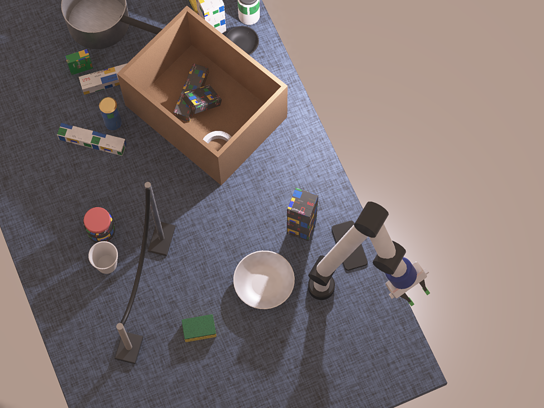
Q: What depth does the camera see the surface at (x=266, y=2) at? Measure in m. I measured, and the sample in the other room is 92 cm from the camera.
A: Roughly 5.19 m from the viewpoint.
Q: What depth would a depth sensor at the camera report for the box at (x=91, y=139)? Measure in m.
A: Around 3.93 m.
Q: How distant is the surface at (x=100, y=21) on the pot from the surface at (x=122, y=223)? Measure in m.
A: Roughly 0.68 m in a straight line.
